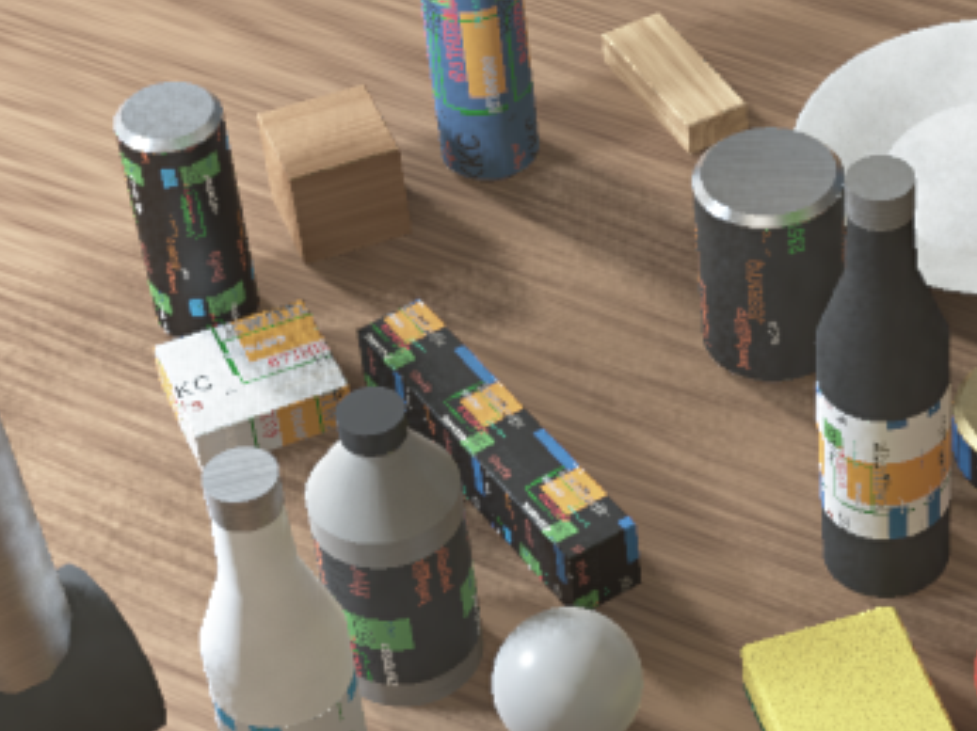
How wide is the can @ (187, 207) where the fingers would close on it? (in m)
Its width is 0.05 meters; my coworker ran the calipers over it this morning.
0.05
